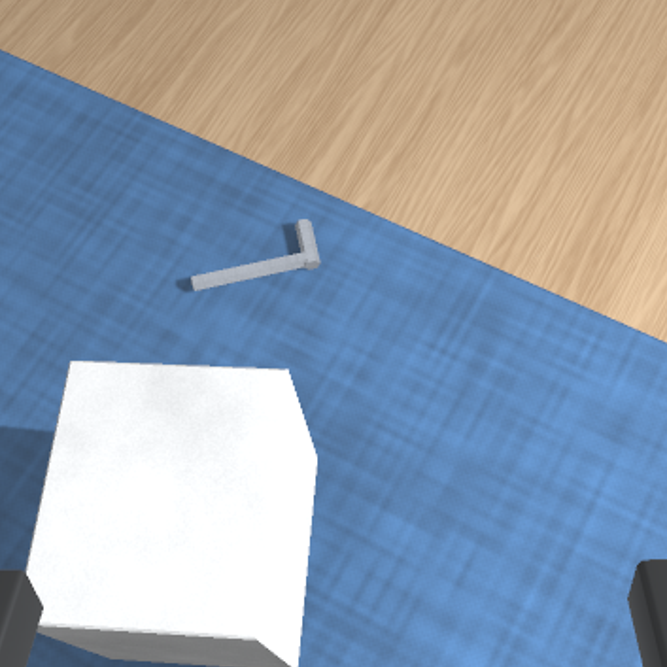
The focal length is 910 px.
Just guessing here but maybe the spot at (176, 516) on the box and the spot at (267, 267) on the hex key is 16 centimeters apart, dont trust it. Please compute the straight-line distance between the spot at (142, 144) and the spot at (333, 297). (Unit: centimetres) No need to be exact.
12
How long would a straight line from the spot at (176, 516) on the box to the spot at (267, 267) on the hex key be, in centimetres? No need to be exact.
15
